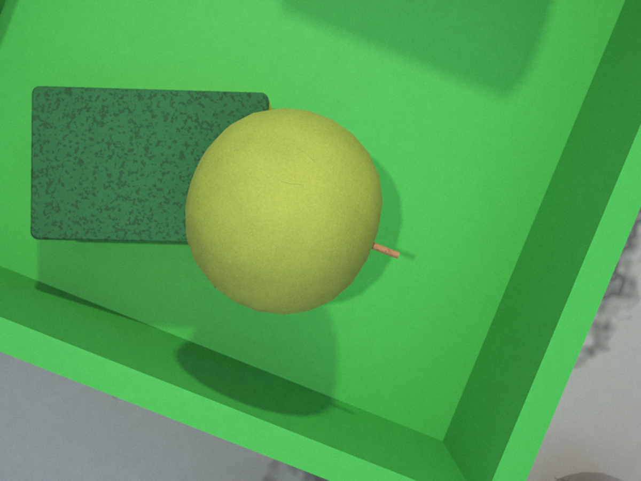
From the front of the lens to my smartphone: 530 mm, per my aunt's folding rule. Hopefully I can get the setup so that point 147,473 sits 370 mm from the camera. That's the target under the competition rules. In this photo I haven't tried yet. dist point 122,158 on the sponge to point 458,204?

158 mm

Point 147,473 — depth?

321 mm

